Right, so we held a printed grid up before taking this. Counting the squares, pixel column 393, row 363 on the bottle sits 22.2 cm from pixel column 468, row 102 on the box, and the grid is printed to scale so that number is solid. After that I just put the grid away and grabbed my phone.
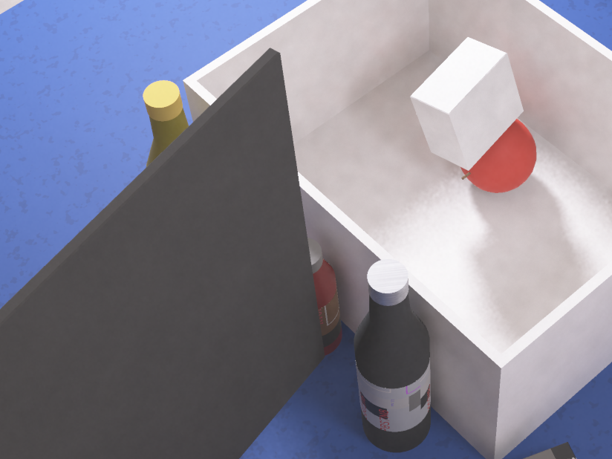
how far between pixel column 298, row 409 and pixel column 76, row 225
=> 25.1 cm
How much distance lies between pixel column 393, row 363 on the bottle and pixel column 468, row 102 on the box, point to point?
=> 22.2 cm
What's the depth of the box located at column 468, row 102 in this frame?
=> 91.3 cm
